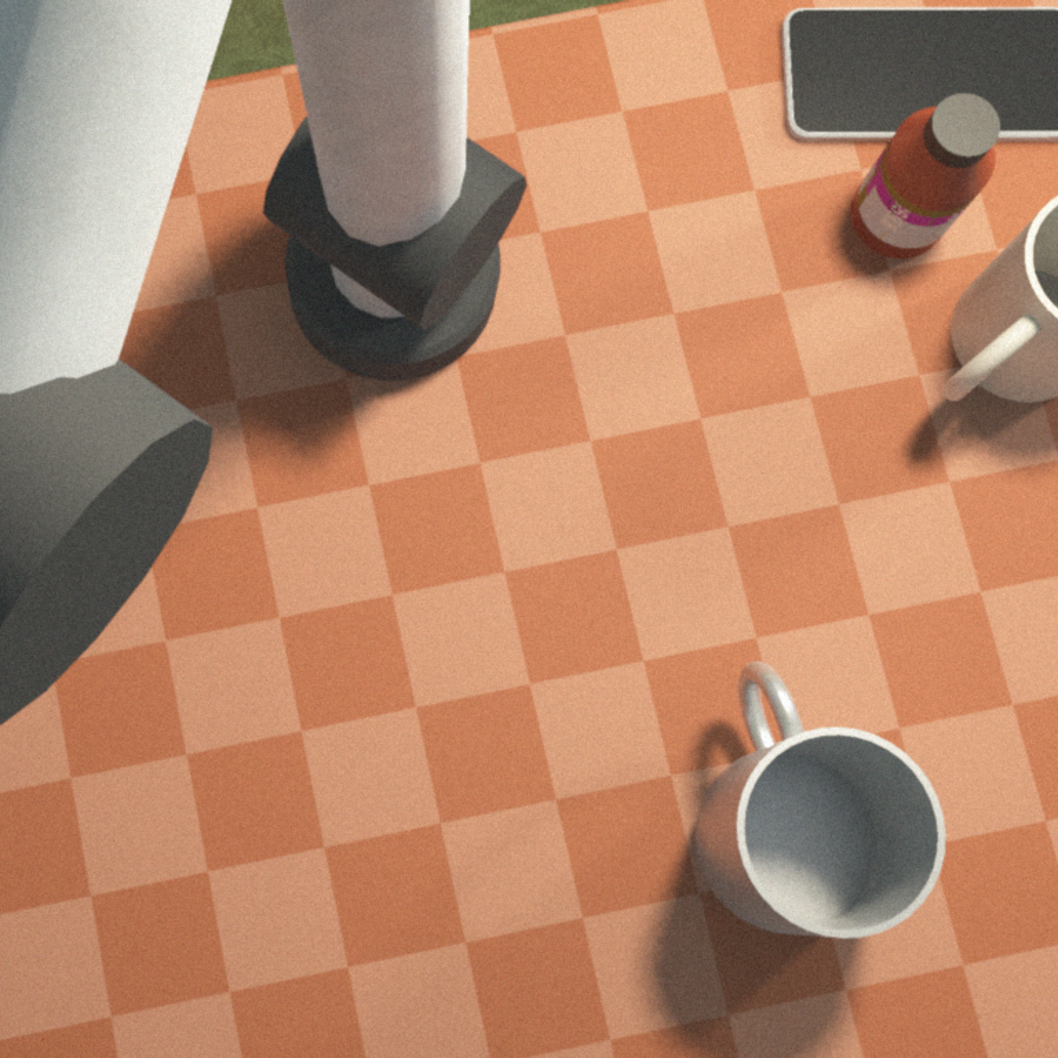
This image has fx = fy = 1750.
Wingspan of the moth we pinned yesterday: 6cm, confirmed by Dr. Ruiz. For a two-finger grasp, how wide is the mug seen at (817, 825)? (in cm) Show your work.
Depth ≈ 75.1 cm
Edge pixels: (713, 780), (944, 851)
Span in the image = sqrt((944 - 713)^2 + (851 - 780)^2) = 242 px
Actual span = depth * span in the image / focal length = 75.1 * 242 / 1750 = 10.4 cm
